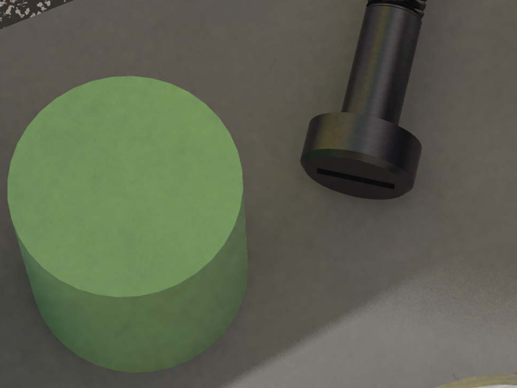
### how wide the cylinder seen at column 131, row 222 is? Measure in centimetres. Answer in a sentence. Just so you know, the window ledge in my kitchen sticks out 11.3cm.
Measured across, the cylinder seen at column 131, row 222 comes to 5.6 cm.

